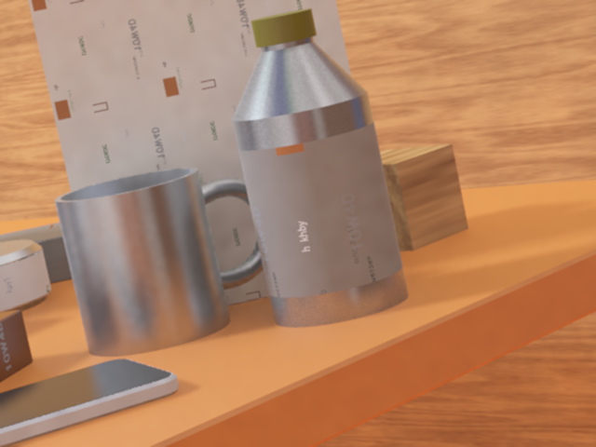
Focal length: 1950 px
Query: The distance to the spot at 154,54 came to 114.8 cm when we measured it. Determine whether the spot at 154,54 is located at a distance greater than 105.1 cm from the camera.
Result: Yes.
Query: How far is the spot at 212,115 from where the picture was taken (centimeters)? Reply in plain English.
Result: The depth is 115.6 cm.
